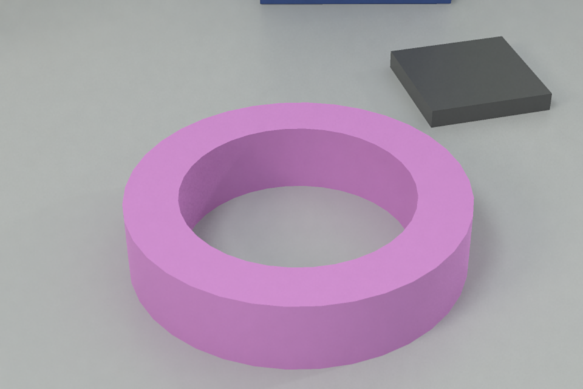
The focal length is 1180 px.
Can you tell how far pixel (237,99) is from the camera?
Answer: 47 centimetres
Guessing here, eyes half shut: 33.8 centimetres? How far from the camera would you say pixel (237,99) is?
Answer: 47 centimetres
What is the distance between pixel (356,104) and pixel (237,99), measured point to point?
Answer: 4.7 centimetres
